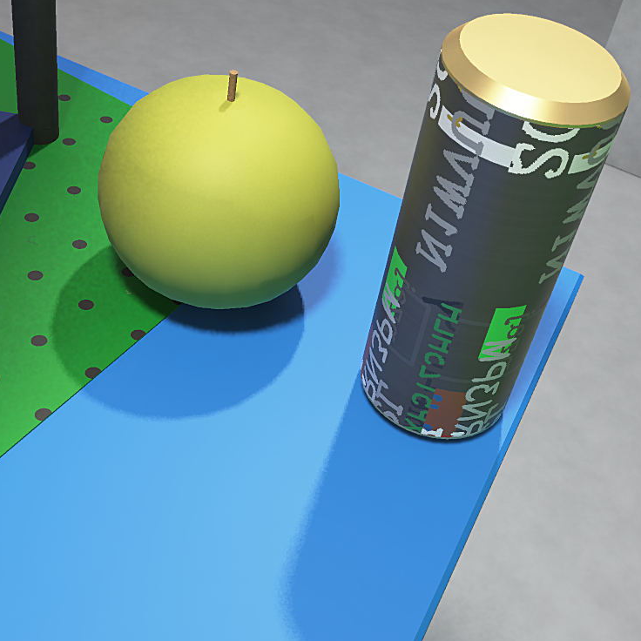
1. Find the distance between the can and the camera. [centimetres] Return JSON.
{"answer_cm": 28.3}
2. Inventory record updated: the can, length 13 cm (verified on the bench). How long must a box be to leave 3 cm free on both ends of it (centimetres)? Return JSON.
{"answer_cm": 19}
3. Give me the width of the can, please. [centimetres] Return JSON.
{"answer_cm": 4.8}
